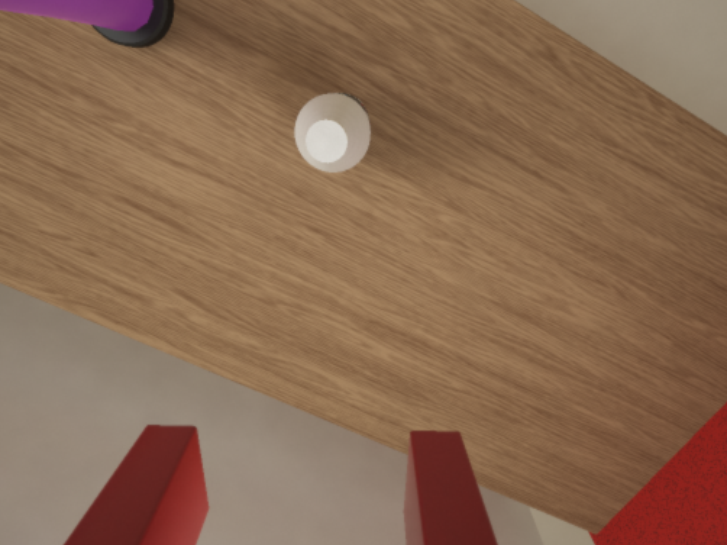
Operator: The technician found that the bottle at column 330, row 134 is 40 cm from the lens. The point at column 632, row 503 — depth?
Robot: Roughly 87.4 cm.
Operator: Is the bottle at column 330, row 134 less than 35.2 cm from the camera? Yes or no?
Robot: No.
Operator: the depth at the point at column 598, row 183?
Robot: Roughly 66 cm.
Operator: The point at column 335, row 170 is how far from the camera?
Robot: Roughly 47.9 cm.
